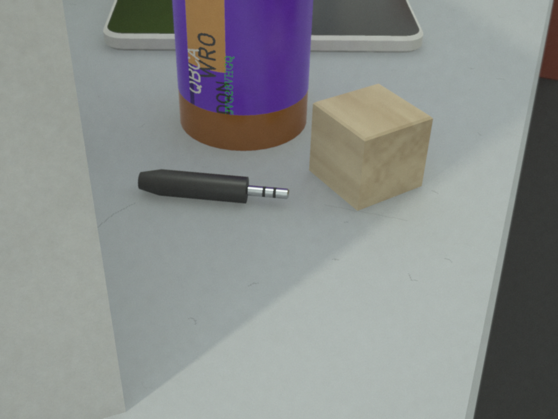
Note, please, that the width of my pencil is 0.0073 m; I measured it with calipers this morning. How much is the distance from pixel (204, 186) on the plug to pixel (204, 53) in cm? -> 4.7
